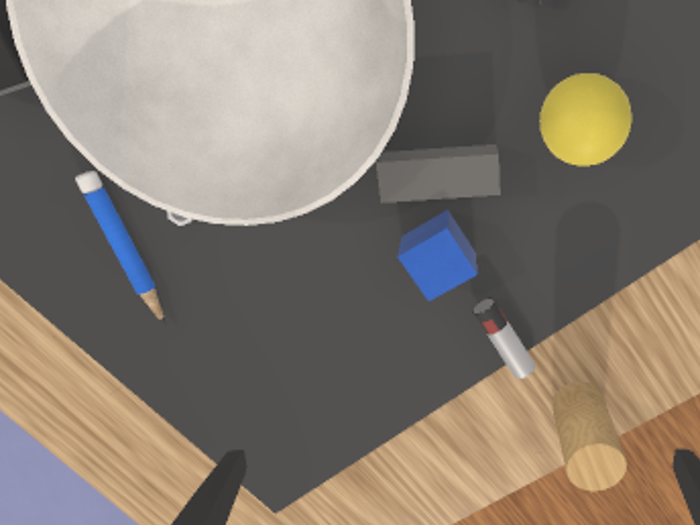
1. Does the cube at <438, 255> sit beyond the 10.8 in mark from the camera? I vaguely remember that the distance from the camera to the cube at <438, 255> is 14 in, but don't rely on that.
yes
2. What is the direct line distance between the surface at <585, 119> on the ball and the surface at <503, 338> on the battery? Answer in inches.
5.3
